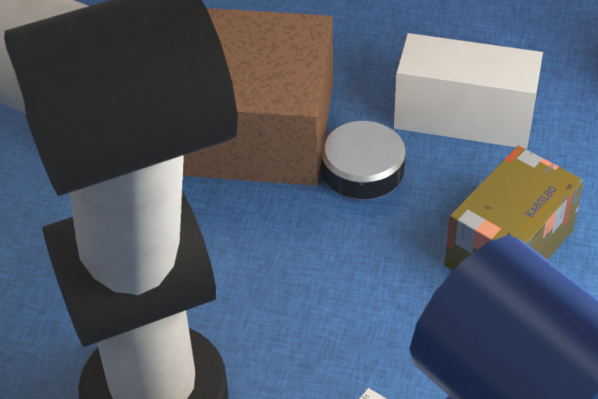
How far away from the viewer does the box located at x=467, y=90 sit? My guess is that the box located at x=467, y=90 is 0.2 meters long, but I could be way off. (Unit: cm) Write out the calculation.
Real size ~ 14.1 cm
Edges: (395, 79), (535, 100)
Apparent size = sqrt((535 - 395)**2 + (100 - 79)**2) = 142 px
Focal length ~ 1270 px
Depth = focal length * real size / apparent size = 1270 * 14.1 / 142 = 126.1 cm
